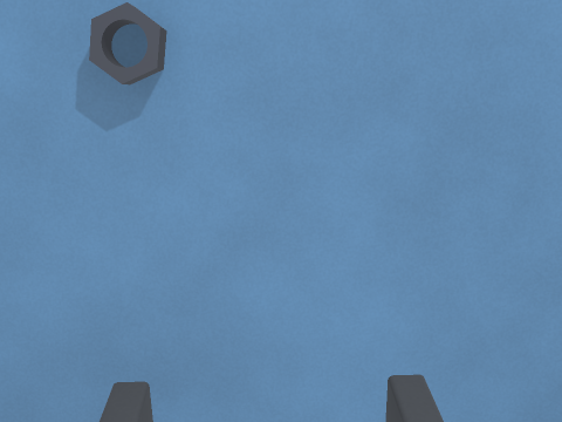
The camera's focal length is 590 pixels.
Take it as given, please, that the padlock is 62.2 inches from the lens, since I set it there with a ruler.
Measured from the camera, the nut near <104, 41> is 5.4 inches away.
